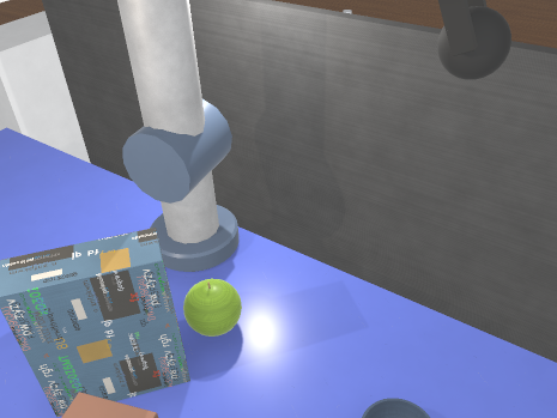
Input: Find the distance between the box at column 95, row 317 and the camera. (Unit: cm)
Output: 55.8 centimetres
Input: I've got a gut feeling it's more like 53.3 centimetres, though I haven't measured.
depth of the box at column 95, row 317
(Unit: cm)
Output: 55.8 centimetres
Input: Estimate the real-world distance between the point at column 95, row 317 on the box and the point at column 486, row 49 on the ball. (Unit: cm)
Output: 46.2 centimetres
